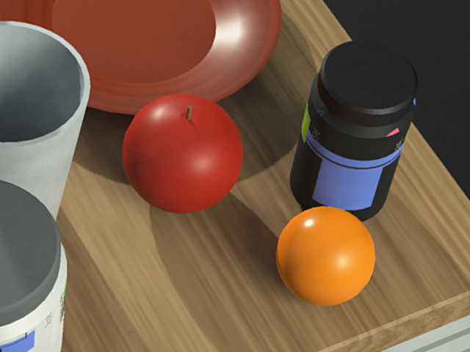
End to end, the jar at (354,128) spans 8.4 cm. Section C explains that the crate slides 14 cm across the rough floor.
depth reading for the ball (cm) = 74.3
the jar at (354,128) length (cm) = 8.4
